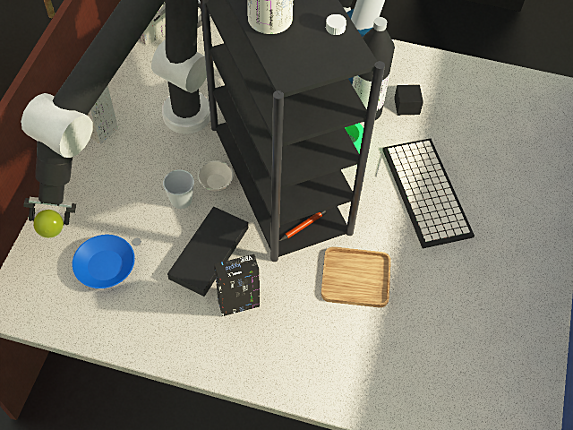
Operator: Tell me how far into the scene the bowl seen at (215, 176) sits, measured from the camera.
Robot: about 1.93 m
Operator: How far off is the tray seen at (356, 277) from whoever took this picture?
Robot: about 1.78 m
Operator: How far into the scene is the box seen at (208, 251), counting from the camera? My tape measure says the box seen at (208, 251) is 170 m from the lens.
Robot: It looks closer to 1.78 m, so I'd double-check that 170 m.
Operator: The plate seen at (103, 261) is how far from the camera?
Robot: about 1.79 m
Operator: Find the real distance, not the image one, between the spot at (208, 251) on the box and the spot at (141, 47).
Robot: about 0.71 m
